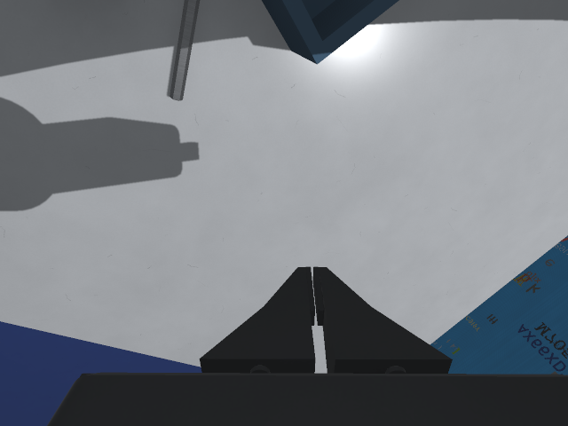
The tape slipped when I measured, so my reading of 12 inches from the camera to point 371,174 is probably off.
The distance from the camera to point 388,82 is 8.5 inches.
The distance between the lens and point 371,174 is 9.9 inches.
